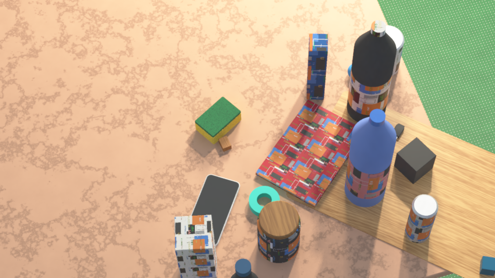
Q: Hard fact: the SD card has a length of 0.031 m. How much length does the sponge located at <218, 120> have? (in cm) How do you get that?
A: Depth ≈ 227.9 cm
Endpoints: (202, 134), (234, 105)
Span in the image = √((234 - 202)² + (134 - 105)²) = 43 px
Focal length ≈ 1030 px
Physical span = depth · span in the image / focal length = 227.9 · 43 / 1030 = 9.5 cm
